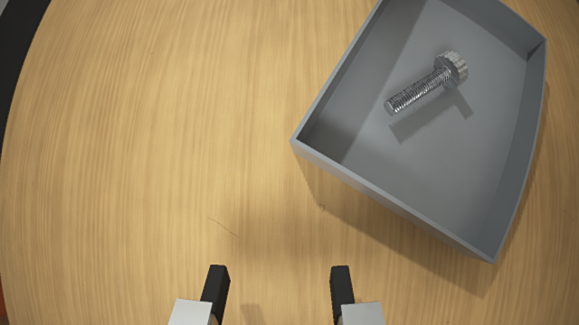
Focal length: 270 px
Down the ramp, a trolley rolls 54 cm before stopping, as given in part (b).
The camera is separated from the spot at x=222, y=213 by 15.7 cm.
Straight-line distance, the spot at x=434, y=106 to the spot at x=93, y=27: 32 cm.
